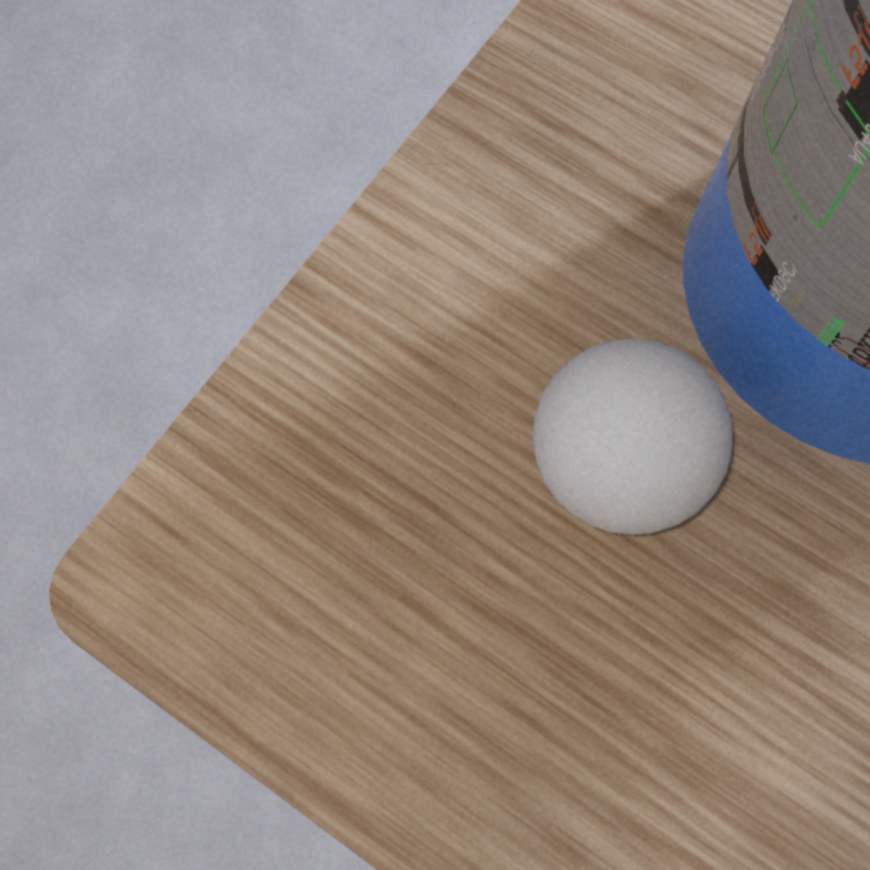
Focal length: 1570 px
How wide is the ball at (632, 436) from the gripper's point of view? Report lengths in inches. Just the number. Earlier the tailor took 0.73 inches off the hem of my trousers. 1.5
